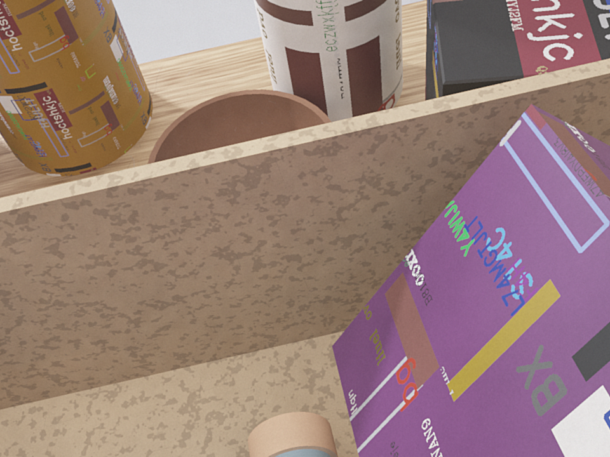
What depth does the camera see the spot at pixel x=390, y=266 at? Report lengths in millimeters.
Roughly 266 mm
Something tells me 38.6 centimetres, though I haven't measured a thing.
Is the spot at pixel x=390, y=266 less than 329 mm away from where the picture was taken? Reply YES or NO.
YES
